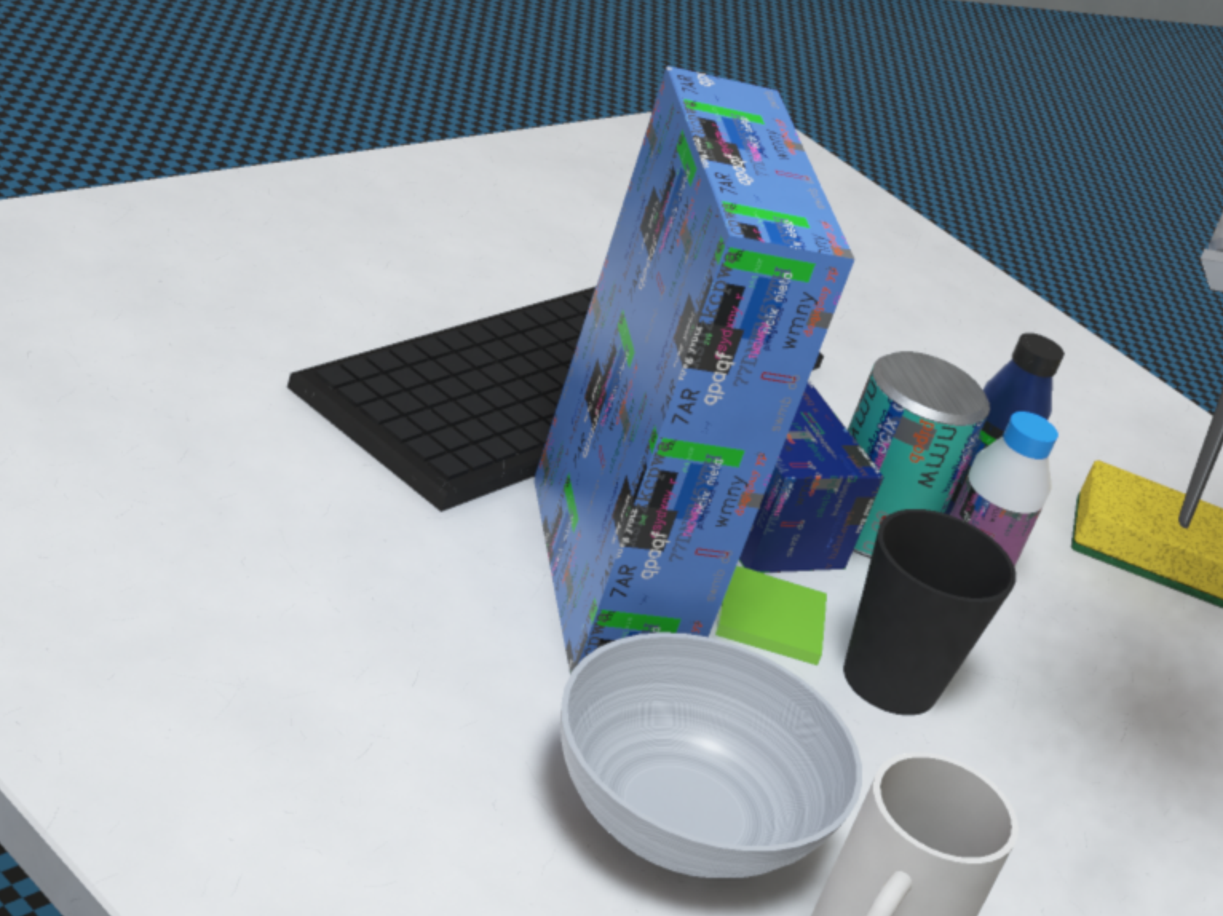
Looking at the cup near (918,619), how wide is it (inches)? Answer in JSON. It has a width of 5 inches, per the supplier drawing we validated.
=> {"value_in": 5}
